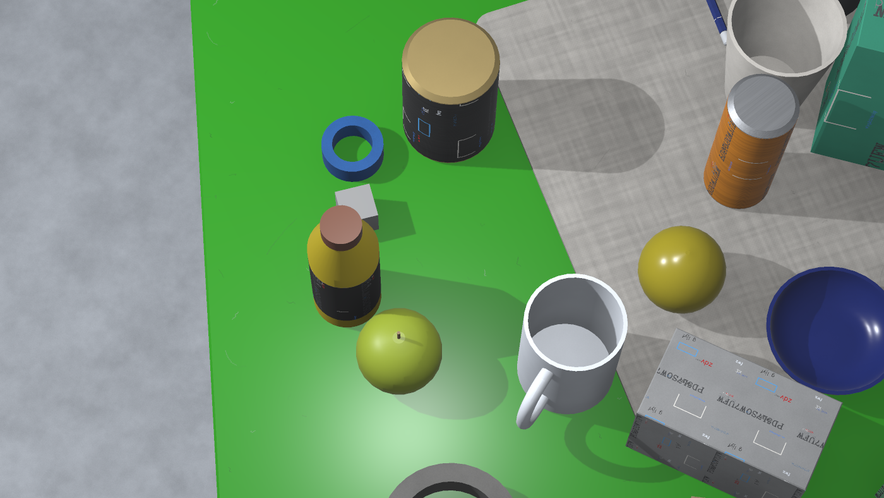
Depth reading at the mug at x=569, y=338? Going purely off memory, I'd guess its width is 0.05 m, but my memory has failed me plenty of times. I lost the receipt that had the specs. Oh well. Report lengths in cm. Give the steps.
Actual size ≈ 7.2 cm
Edge pixels: (520, 347), (618, 361)
Apparent size = √((618 − 520)² + (361 − 347)²) = 99 px
Focal length ≈ 1900 px
Depth = focal length × actual size / apparent size = 1900 × 7.2 / 99 = 138.2 cm
